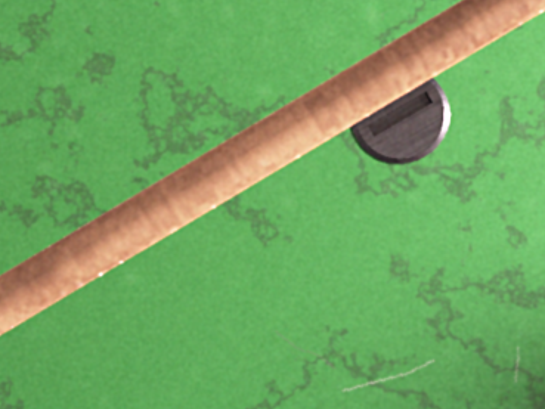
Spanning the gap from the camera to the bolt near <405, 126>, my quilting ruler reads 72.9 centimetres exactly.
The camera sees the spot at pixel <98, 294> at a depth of 112 centimetres.
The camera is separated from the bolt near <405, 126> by 72.9 centimetres.
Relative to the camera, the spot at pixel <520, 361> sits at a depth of 112.6 centimetres.
